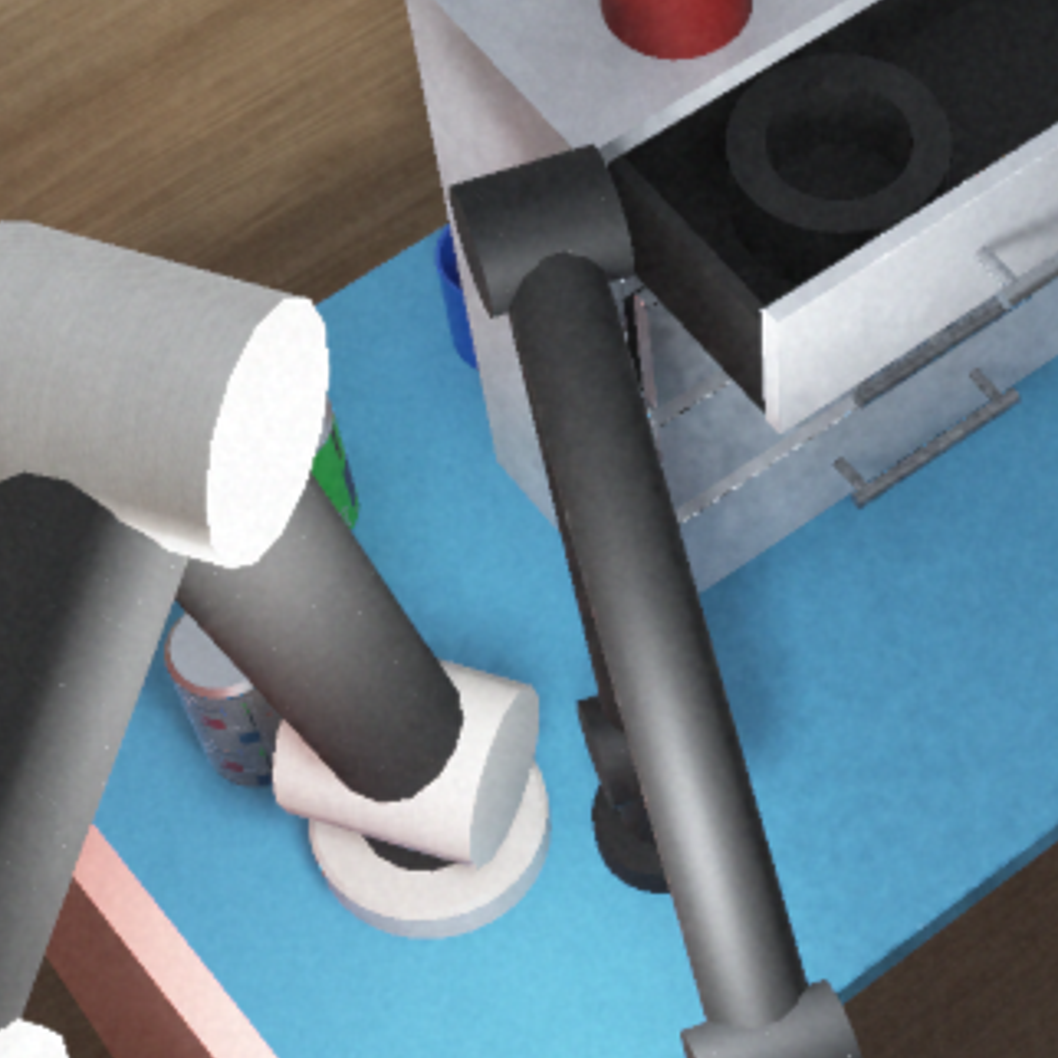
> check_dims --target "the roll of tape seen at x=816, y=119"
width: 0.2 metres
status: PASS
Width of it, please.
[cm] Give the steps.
Real span = 20.0 cm (given)
So the width is 20.0 cm.
